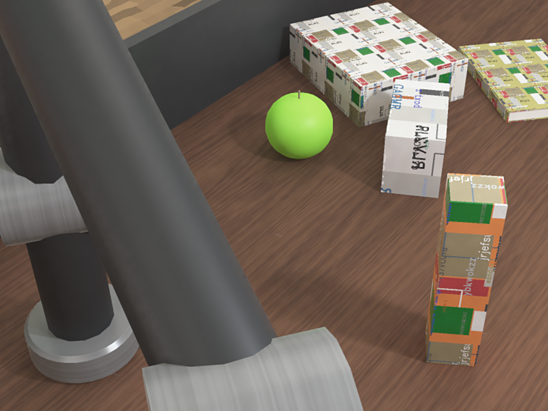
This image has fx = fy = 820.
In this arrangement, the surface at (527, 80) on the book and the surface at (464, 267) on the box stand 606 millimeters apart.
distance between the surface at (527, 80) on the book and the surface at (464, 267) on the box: 606 millimeters
